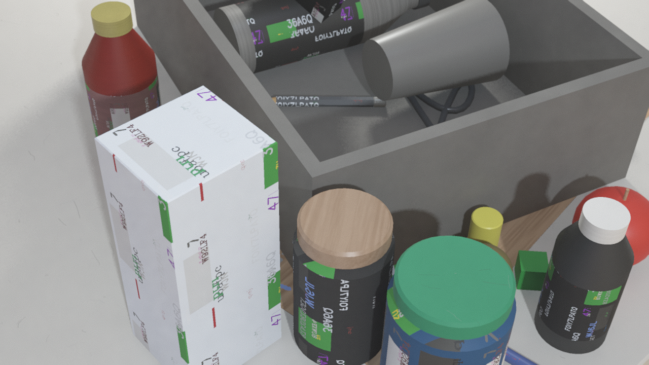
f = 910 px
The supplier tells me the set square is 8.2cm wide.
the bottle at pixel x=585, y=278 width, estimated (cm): 5
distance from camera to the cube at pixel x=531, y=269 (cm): 67.3
